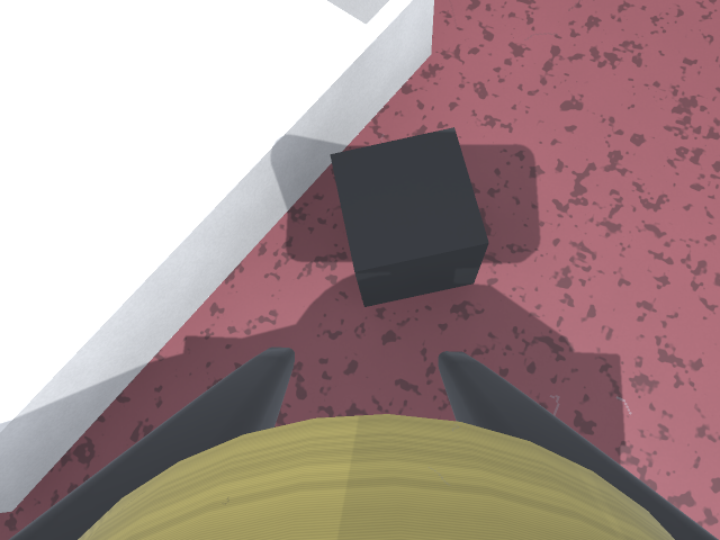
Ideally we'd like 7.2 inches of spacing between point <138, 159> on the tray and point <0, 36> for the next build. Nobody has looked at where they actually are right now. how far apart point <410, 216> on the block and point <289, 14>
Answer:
~4.2 inches.
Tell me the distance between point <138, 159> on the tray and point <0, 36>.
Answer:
~3.2 inches.
